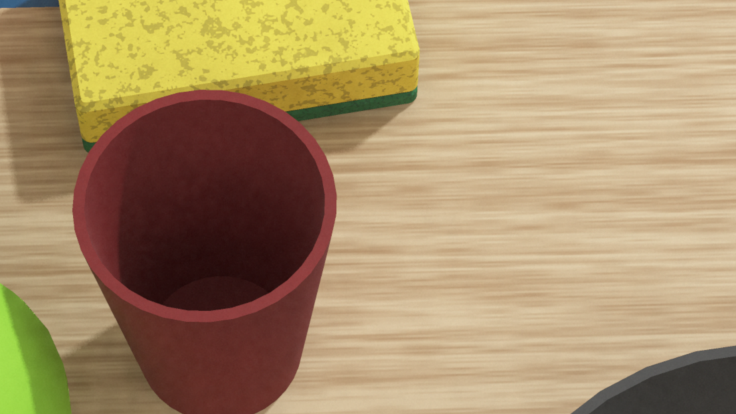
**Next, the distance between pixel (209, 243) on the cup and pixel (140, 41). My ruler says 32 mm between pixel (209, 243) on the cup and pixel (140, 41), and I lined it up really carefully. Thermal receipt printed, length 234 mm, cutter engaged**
32 mm.

